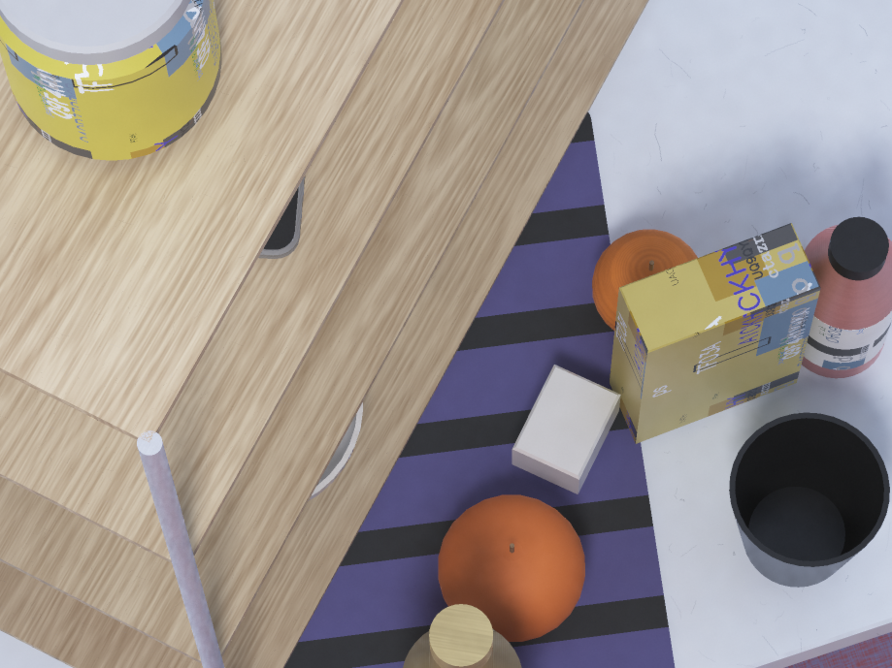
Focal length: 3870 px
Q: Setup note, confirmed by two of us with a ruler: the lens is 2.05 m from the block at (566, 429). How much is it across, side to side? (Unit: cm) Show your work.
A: Depth ~ 205.0 cm (as stated)
Edges: (531, 412), (601, 446)
Span in the image = sqrt((601 - 531)**2 + (446 - 412)**2) = 78 px
Real span = depth * span in the image / focal length = 205.0 * 78 / 3870 = 4.1 cm
